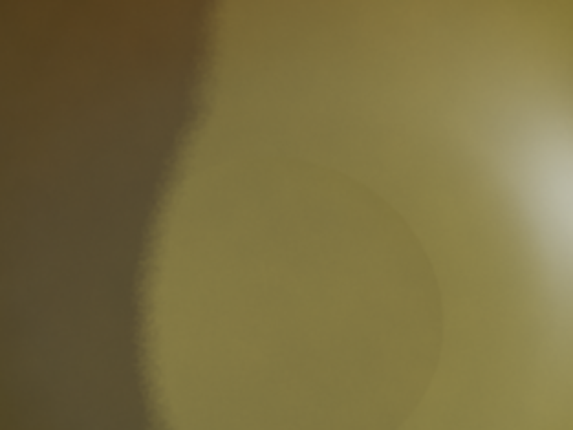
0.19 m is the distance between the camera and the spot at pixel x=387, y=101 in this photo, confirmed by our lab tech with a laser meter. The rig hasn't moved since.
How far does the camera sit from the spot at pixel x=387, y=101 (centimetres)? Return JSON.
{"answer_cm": 19}
